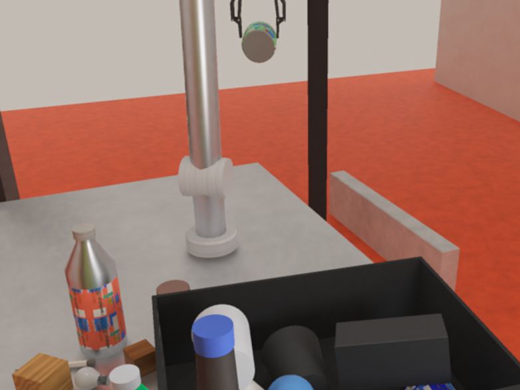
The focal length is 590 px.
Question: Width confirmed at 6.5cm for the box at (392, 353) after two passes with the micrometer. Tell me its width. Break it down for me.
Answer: True size ~ 6.5 cm (your figure)
So the width is 6.5 cm.
